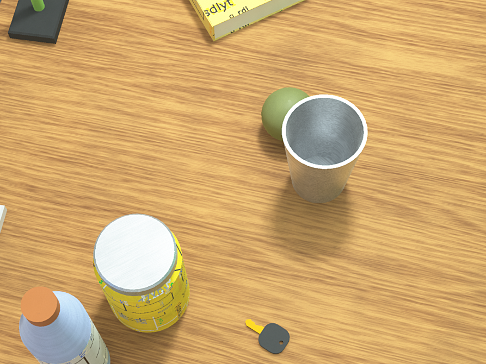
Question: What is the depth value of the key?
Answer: 90cm

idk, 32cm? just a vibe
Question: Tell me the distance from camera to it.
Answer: 90cm

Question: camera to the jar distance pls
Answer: 82cm

